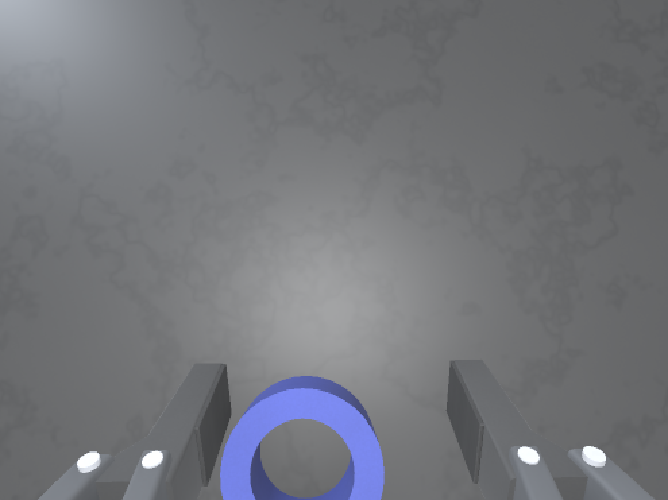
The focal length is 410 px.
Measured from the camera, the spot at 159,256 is 151 millimeters away.
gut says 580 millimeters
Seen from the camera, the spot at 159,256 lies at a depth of 151 millimeters.
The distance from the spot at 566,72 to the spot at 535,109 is 21 millimeters.
